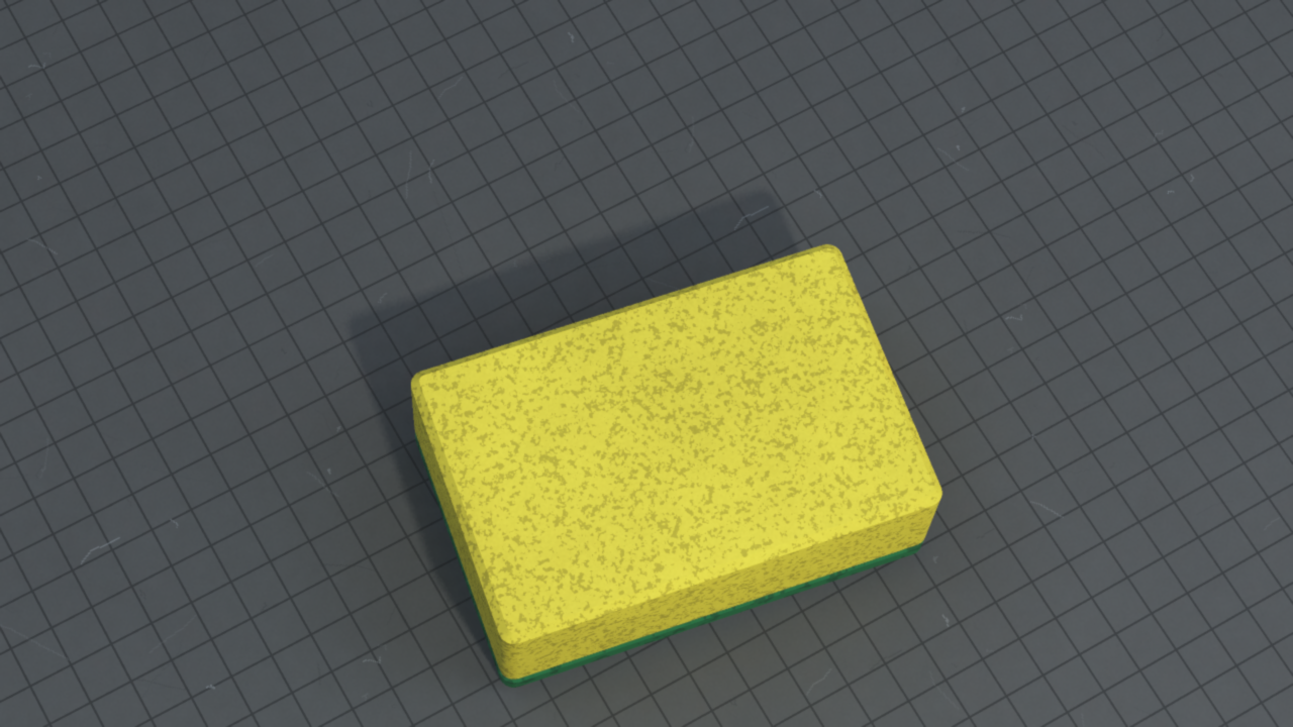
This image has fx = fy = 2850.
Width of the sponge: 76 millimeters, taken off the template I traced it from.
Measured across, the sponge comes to 76 millimeters.
